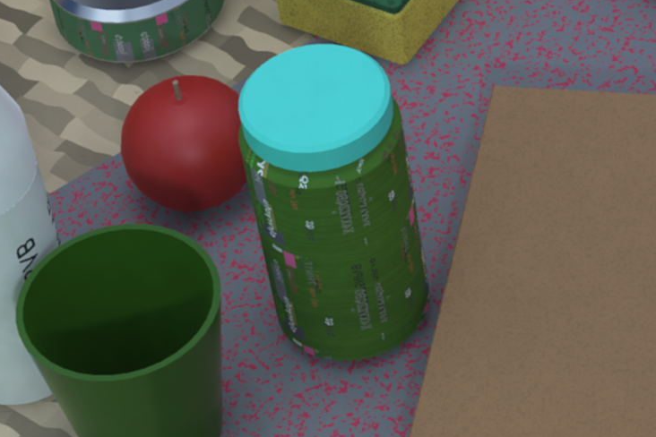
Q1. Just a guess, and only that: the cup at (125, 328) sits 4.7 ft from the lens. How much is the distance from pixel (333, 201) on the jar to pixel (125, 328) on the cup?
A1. I get 0.4 ft.

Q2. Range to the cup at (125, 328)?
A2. Maybe 4.2 ft.

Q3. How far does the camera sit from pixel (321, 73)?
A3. Looks like 4 ft.

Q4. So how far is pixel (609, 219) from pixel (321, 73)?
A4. About 0.5 ft.

